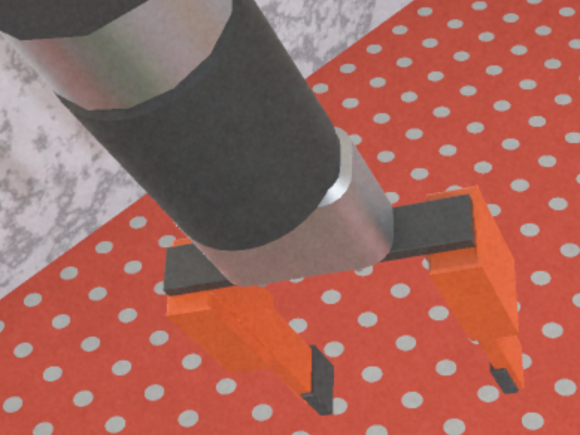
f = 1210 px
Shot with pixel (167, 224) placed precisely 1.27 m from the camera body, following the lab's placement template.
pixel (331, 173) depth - 0.46 m
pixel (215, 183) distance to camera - 0.42 m
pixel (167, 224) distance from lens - 1.27 m
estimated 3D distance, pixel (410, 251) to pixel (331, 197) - 0.06 m
